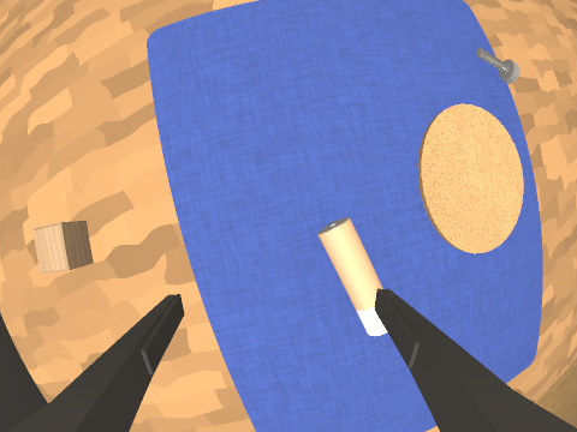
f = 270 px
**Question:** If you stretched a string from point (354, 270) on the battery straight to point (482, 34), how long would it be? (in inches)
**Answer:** 8.7

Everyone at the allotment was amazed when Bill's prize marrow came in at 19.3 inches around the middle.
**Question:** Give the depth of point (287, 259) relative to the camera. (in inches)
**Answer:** 5.7

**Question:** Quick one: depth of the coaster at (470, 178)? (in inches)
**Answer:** 5.8

